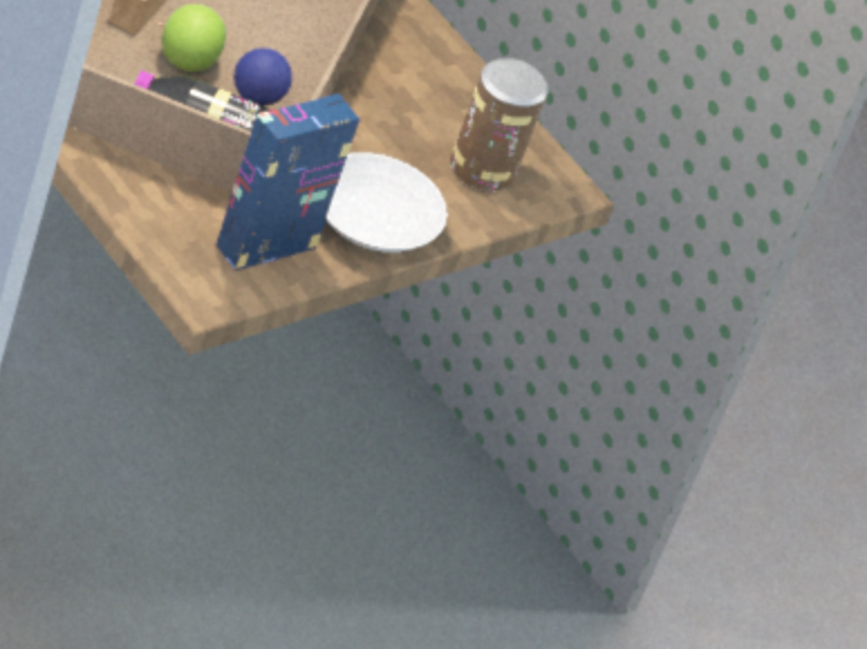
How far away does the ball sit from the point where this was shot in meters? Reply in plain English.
Close to 3.87 metres.
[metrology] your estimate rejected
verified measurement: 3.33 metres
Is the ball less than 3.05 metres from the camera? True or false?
False.
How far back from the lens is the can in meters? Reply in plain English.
The camera is 3.34 metres from the can.
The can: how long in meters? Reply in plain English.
It's 0.11 metres long.
